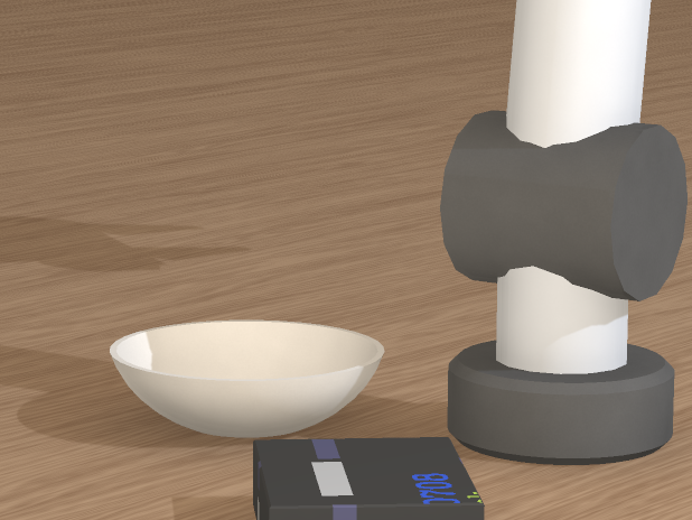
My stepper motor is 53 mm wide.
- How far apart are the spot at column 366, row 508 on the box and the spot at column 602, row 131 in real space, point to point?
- ~231 mm
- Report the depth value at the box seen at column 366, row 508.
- ~963 mm
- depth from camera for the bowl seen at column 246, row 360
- ~1230 mm
